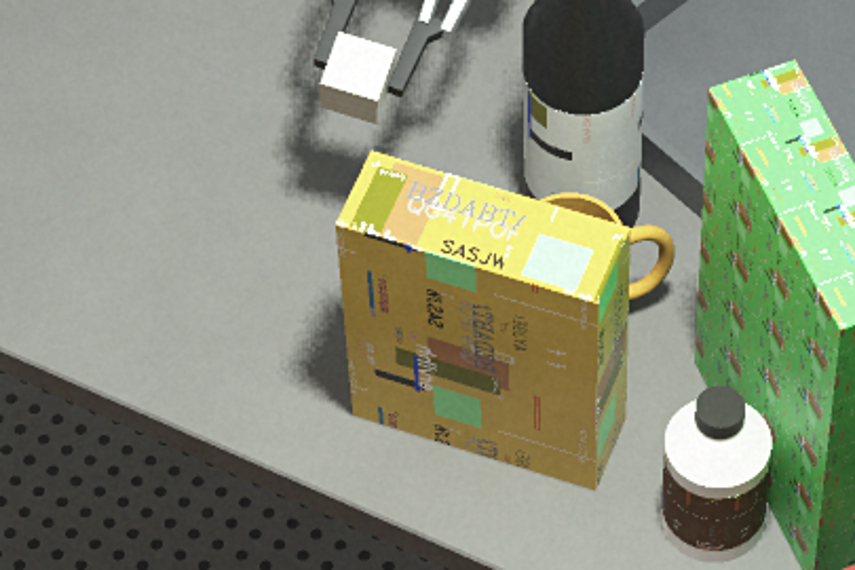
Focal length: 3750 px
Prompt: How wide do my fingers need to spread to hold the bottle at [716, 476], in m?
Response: 0.06

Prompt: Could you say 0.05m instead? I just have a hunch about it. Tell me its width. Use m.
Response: 0.06

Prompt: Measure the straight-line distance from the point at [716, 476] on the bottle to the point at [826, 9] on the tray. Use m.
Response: 0.45

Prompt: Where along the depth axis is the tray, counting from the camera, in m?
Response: 2.56

